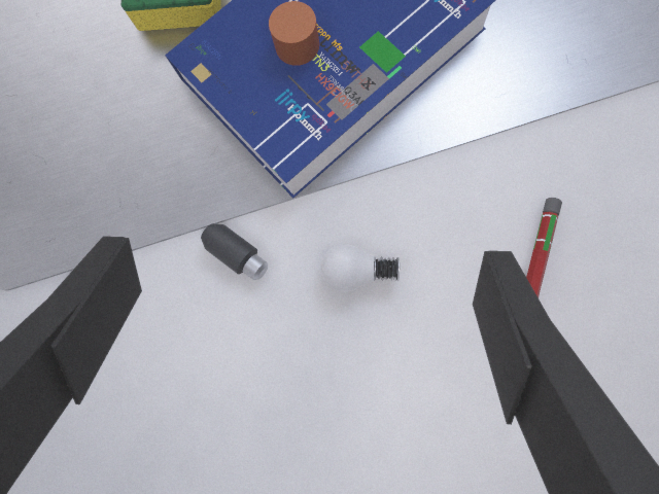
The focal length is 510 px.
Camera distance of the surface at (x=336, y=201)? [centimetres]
37.3
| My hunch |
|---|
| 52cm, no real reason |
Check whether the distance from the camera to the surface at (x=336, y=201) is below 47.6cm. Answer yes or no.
Yes.
